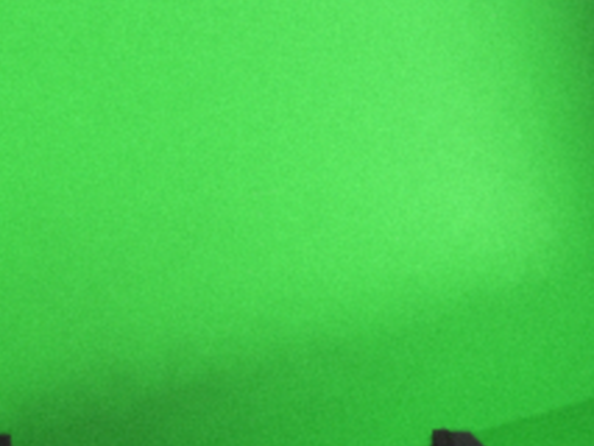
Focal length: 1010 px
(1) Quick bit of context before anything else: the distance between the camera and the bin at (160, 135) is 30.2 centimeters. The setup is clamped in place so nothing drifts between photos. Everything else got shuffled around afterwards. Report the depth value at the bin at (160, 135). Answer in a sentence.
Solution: It's 30.2 centimeters, as stated.
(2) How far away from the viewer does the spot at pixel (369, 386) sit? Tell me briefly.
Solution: 35.5 centimeters.
